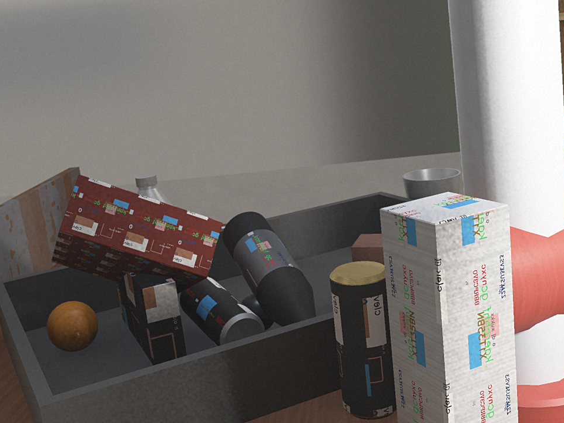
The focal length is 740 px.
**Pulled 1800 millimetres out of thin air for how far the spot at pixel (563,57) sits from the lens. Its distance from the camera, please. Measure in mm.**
2045 millimetres

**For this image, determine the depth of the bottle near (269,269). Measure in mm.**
823 millimetres

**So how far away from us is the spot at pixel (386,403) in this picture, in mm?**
659 millimetres

